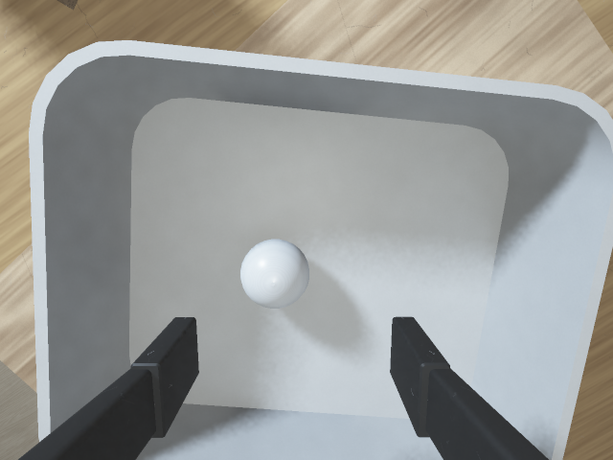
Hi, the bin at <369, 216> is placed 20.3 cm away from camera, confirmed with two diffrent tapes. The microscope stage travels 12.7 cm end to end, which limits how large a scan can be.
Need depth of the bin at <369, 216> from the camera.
20.3 cm
